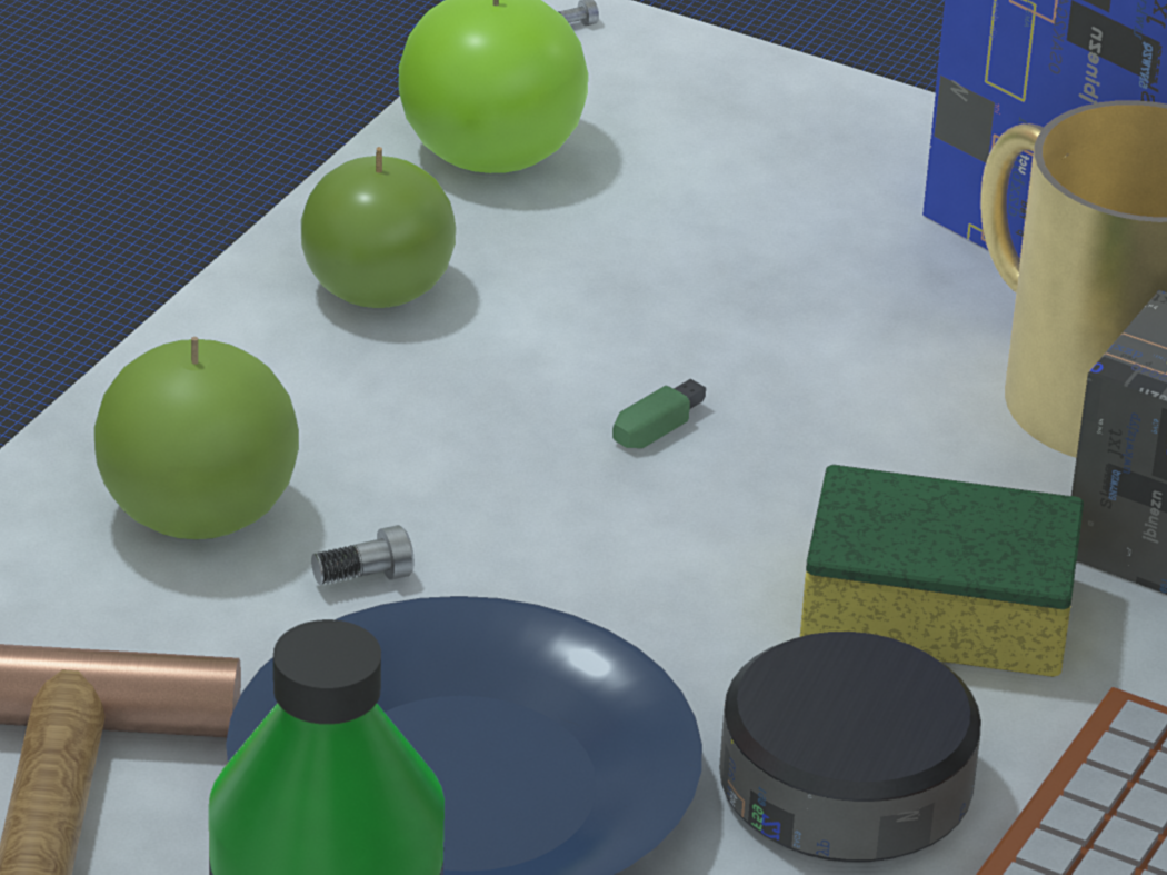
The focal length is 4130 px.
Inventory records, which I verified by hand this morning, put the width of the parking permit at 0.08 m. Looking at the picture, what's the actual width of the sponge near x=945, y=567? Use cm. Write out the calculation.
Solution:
Depth ≈ 142.0 cm
Edges: (808, 552), (1073, 587)
Span in pixels = √((1073 − 808)² + (587 − 552)²) = 267 px
Actual span = depth × span in pixels / focal length = 142.0 × 267 / 4130 = 9.2 cm
